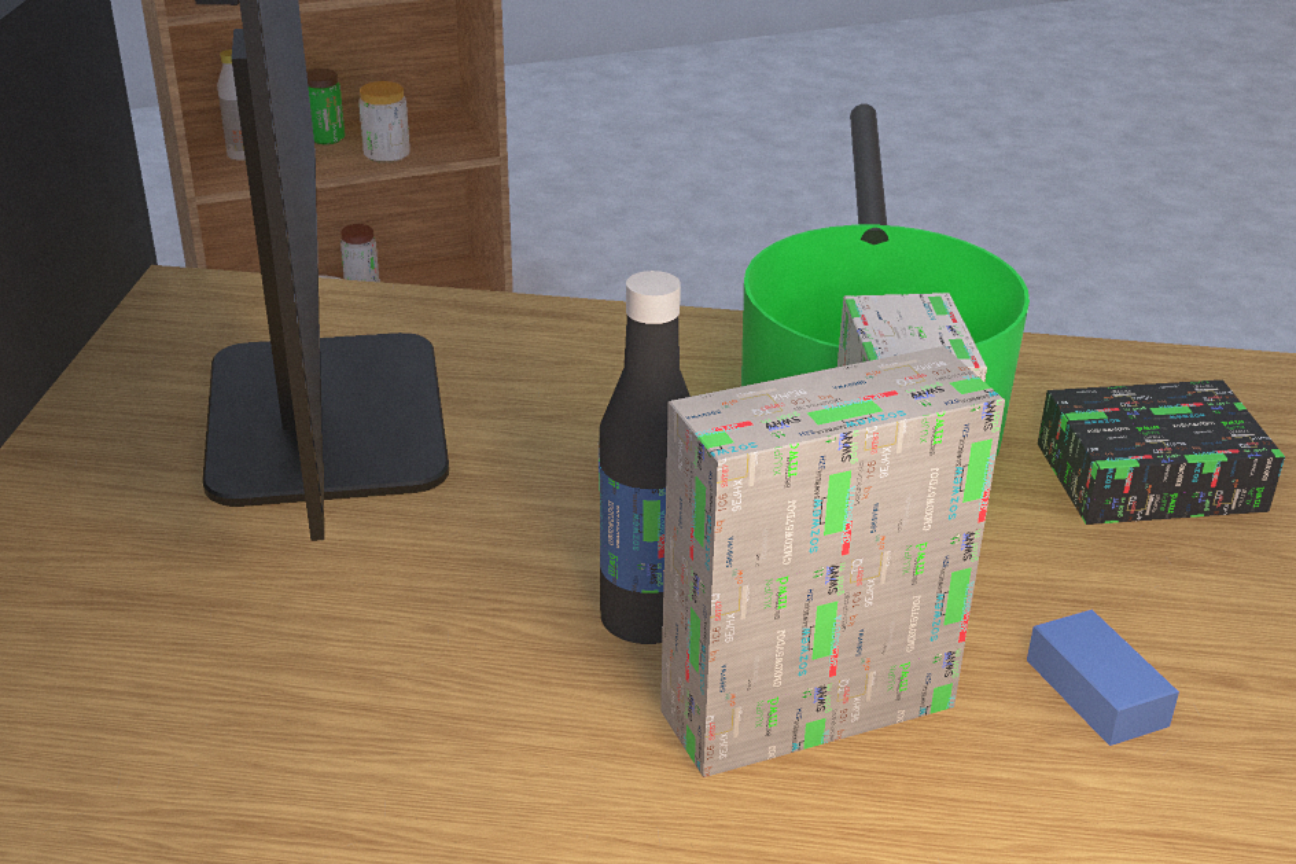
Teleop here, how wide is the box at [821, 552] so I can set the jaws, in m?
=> approximately 0.175 m
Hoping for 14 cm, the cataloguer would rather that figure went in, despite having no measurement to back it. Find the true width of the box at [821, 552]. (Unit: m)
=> approximately 0.175 m
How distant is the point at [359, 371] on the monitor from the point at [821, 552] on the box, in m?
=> approximately 0.532 m
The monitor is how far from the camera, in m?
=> approximately 1.288 m
